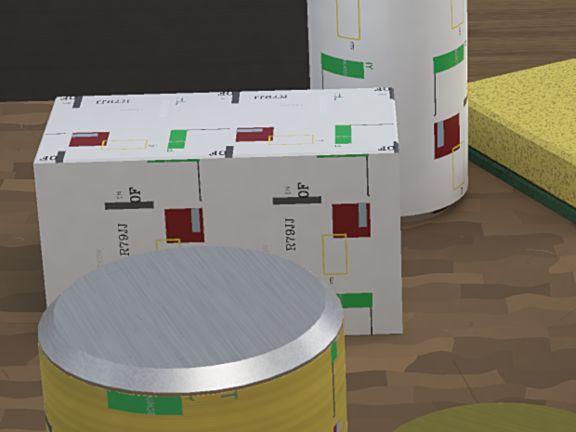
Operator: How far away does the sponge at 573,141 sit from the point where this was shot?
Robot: Somewhere near 0.798 m.
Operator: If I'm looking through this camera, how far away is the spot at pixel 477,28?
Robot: Roughly 3.557 m.
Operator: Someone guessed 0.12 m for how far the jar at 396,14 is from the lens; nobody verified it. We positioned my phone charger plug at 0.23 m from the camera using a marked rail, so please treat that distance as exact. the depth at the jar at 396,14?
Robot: Roughly 0.758 m from the viewpoint.
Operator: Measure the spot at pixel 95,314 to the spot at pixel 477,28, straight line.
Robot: Approximately 3.108 m.
